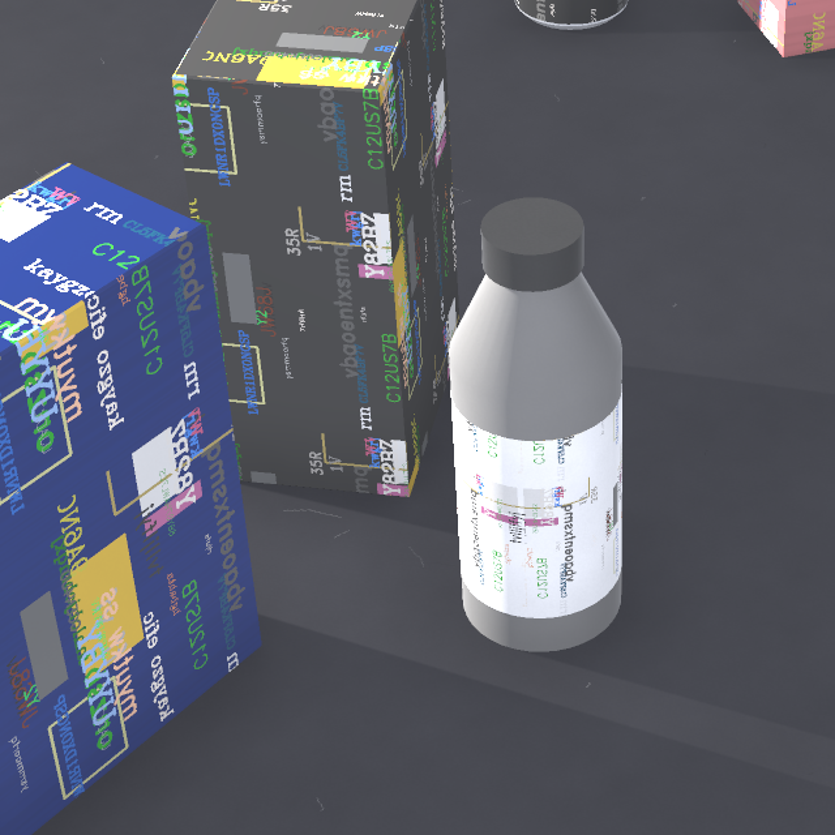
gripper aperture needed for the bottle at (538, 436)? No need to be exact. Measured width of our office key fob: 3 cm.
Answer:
5 cm.
